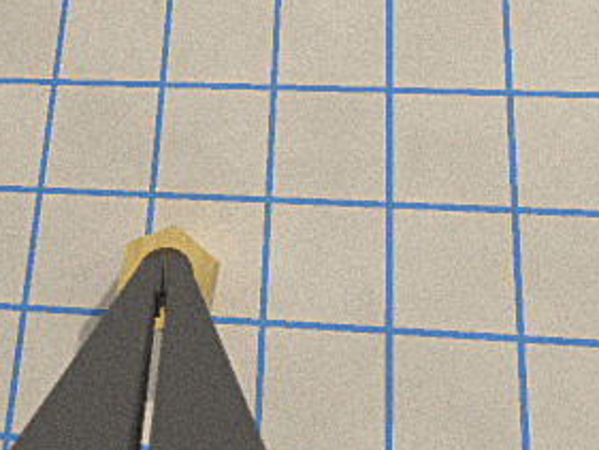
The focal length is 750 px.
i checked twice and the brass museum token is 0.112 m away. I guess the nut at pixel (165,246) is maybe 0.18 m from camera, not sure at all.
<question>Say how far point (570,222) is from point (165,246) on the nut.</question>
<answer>0.116 m.</answer>
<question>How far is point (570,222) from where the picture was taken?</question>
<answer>0.227 m.</answer>
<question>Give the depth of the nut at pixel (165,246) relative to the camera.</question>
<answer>0.213 m.</answer>
